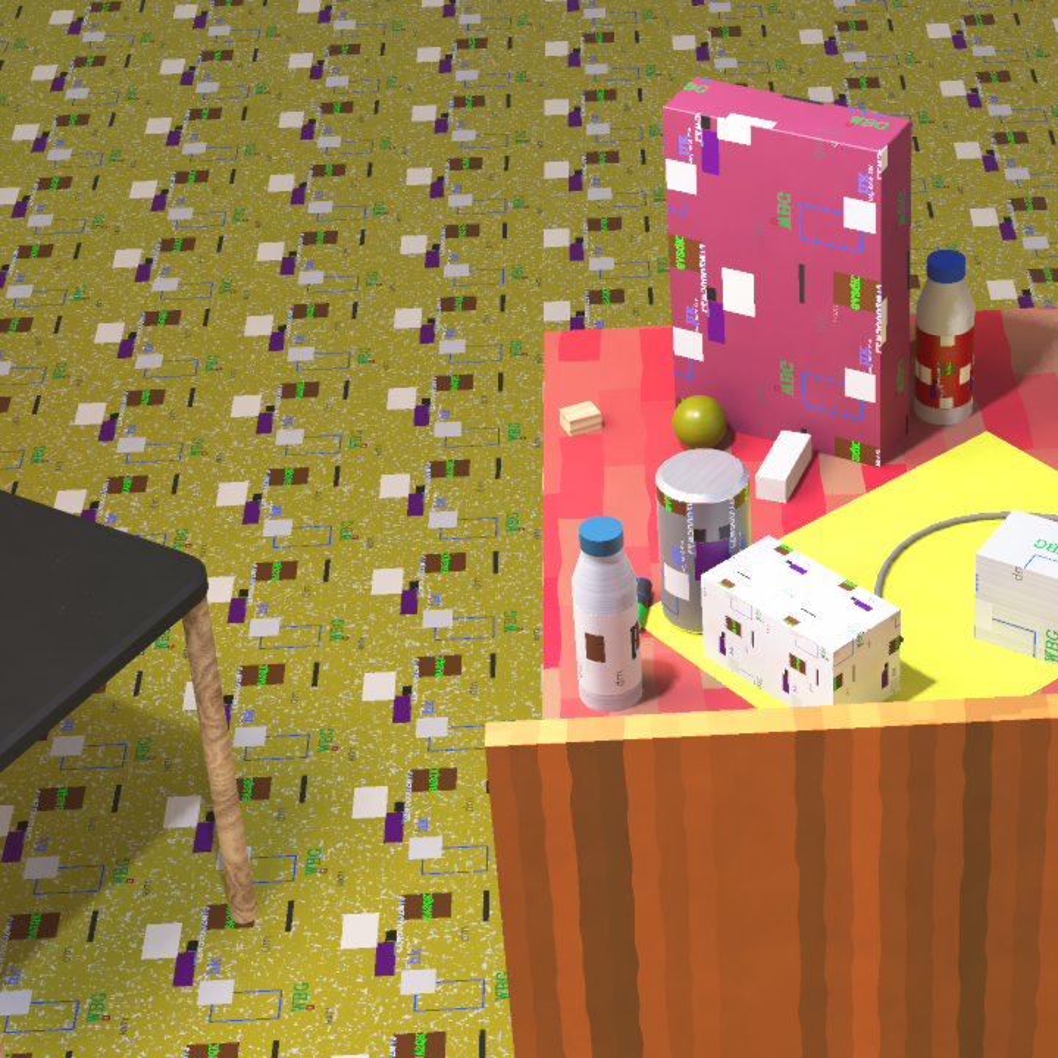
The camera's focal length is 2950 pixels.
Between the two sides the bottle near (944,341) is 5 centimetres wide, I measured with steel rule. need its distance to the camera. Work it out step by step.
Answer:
True size = 5.0 cm (from the question)
Edges: (916, 337), (973, 337)
Size in pixels = 973 - 916 = 57 px
Distance = focal length · true size / size in pixels = 2950 · 5.0 / 57 = 258.8 cm
